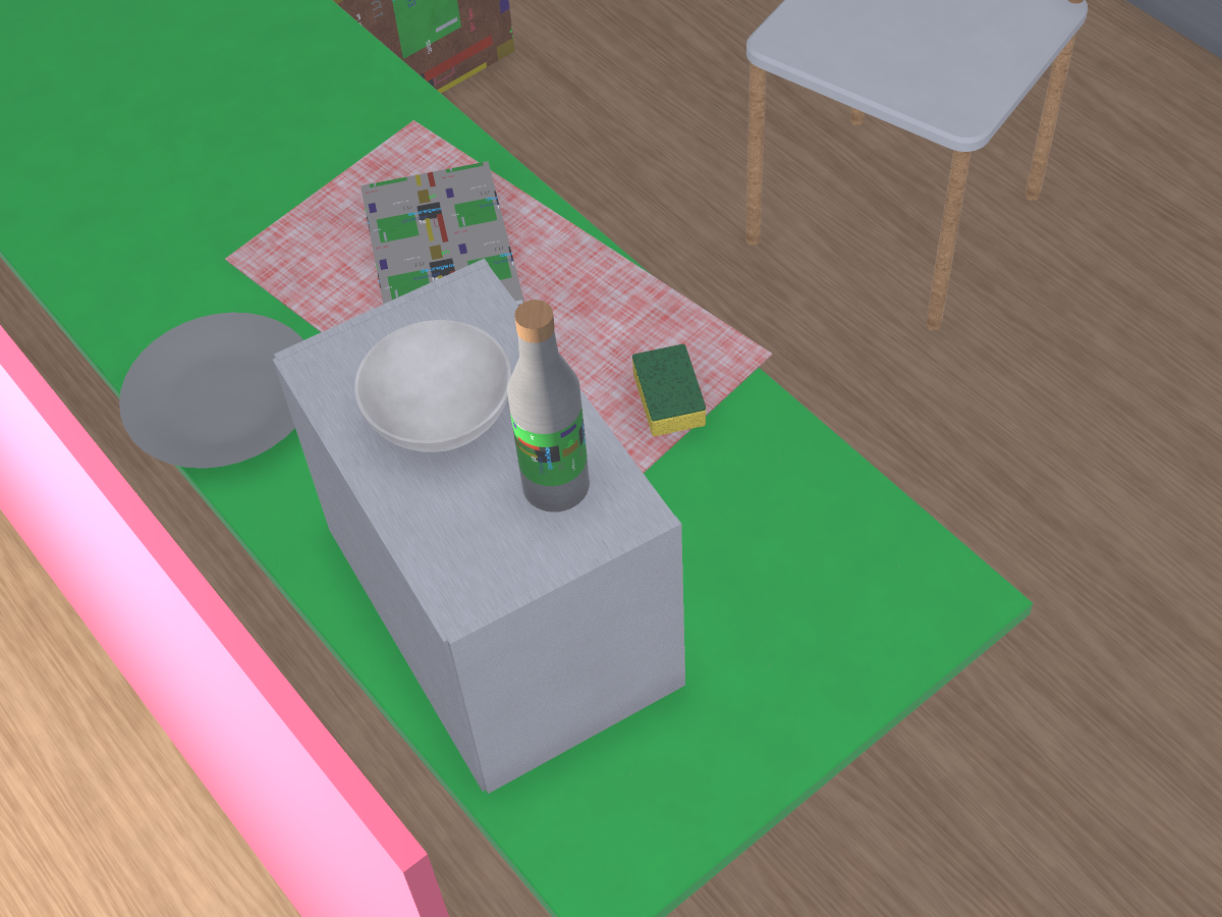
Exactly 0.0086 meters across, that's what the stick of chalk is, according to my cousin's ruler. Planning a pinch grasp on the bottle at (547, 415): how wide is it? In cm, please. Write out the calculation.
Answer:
Distance ≈ 136.8 cm
Opposite edges: (511, 411), (580, 400)
Apparent size = √((580 - 511)² + (411 - 400)²) = 70 px
Focal length ≈ 1670 px
True size = distance × apparent size / focal length = 136.8 × 70 / 1670 = 5.7 cm
